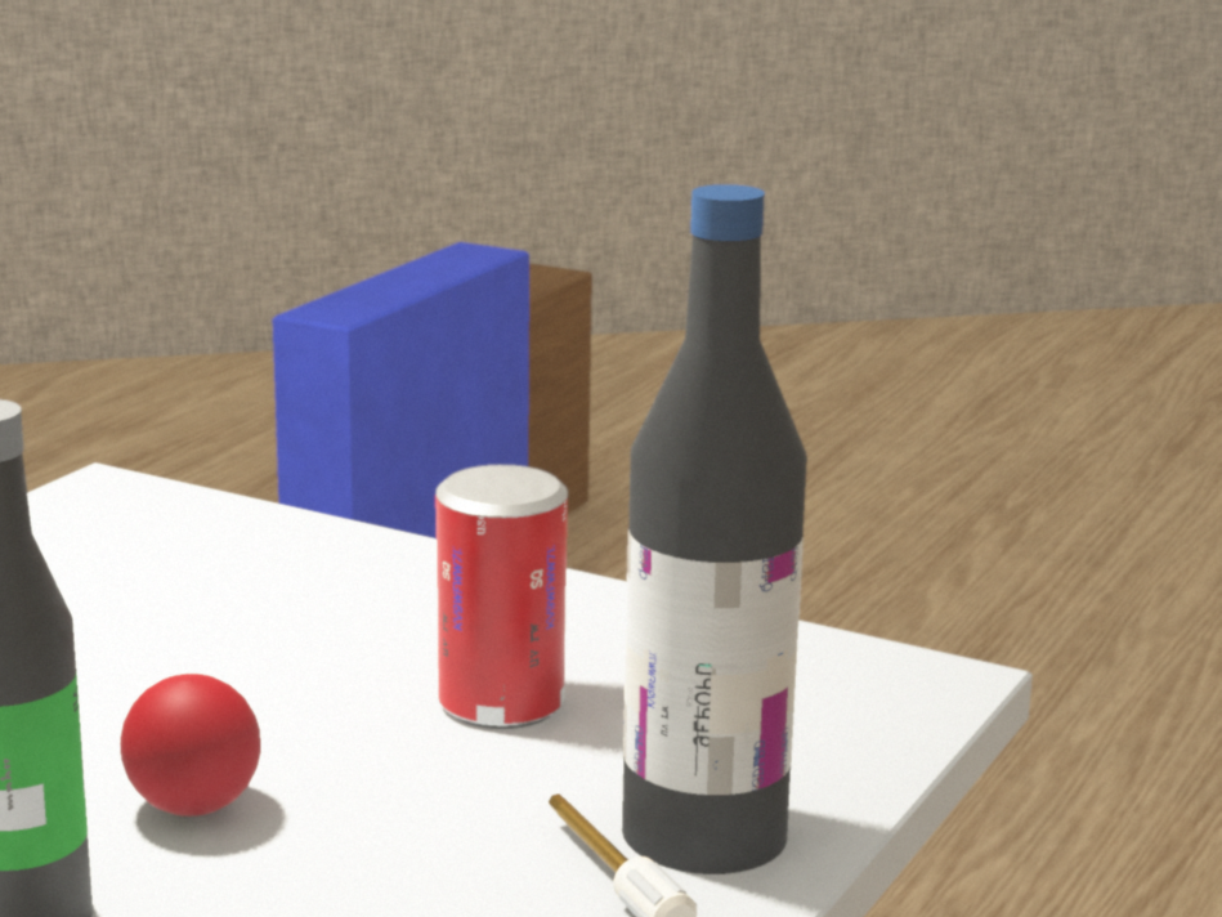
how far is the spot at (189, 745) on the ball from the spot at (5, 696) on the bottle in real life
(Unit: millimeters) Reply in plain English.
Close to 135 millimeters.
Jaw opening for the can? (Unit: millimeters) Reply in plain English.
Looks like 65 millimeters.
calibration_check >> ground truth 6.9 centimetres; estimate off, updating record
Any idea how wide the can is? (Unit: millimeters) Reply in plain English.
69 millimeters wide.
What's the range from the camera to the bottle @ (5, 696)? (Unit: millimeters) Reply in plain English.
Depth: 944 millimeters.
